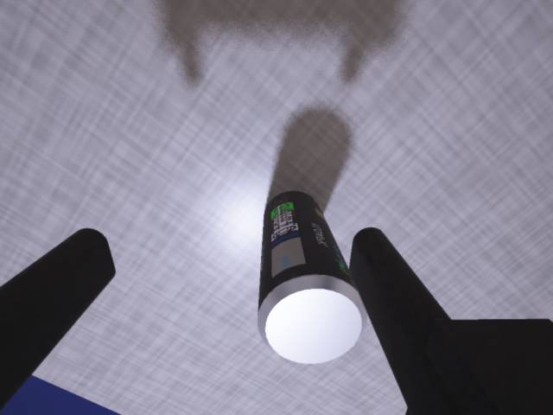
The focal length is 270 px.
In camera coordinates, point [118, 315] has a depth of 0.29 meters.
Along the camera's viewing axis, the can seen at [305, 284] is 0.12 meters out.
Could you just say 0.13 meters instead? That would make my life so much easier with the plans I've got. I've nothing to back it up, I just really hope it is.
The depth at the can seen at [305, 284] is 0.12 meters.
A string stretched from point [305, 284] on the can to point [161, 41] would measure 0.2 meters.
